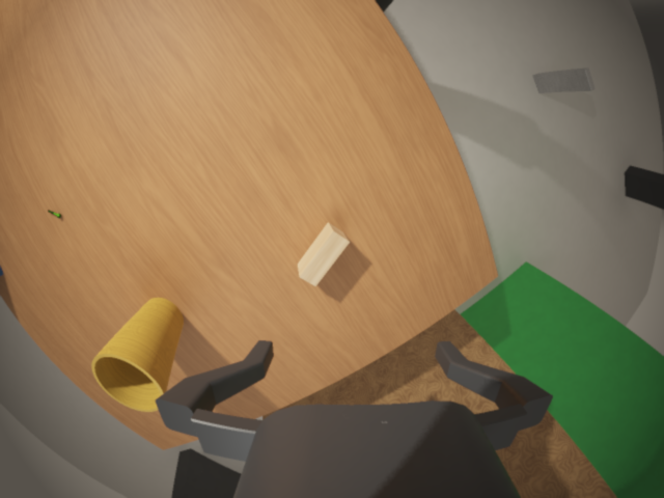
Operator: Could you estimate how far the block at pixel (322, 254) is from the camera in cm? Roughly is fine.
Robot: Relative to the camera, the block at pixel (322, 254) sits at a depth of 23 centimetres.
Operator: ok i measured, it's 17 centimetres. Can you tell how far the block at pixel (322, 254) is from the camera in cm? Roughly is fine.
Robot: The z-distance from the camera to the block at pixel (322, 254) is 17 centimetres.
